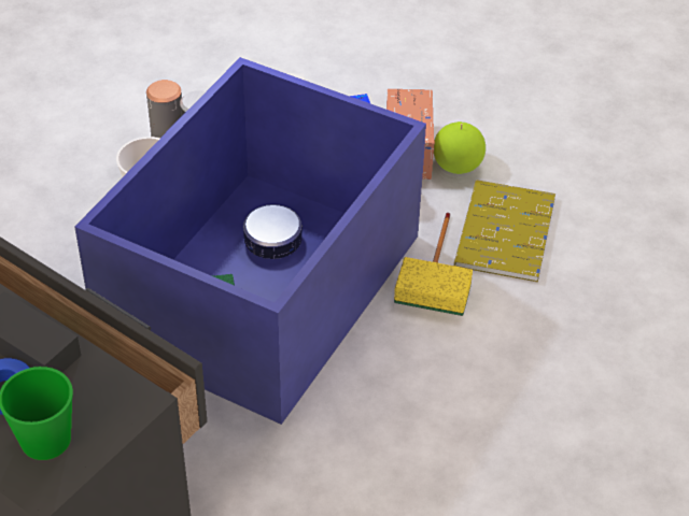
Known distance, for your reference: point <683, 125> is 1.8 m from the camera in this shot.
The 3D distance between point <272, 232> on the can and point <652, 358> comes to 0.4 m.
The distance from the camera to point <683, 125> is 1.8 m.
